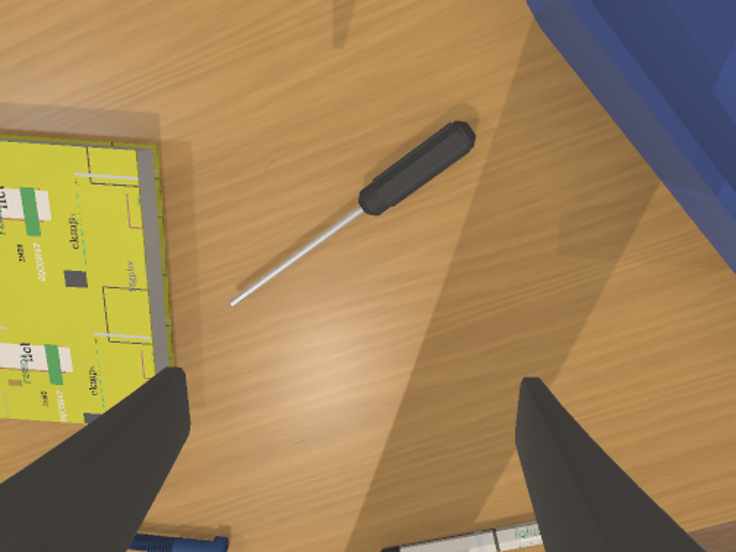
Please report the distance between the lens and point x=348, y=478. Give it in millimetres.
263 mm

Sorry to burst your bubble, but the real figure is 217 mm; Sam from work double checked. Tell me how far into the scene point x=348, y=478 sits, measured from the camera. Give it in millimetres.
217 mm

